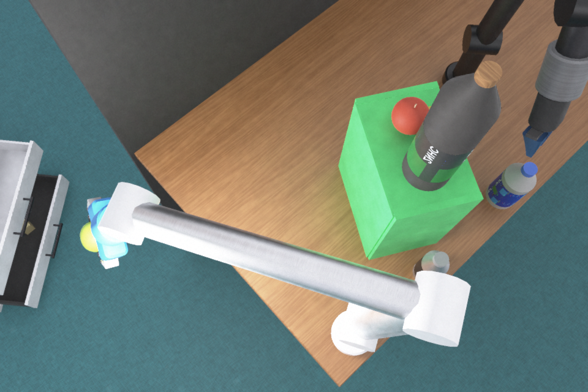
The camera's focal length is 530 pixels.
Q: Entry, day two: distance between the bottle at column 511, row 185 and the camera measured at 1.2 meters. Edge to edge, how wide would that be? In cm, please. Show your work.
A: Depth ~ 120.0 cm (your figure)
Edge pixels: (501, 172), (523, 195)
Size in pixels = sqrt((523 - 501)**2 + (195 - 172)**2) = 32 px
Actual size = depth * size in pixels / focal length = 120.0 * 32 / 530 = 7.2 cm
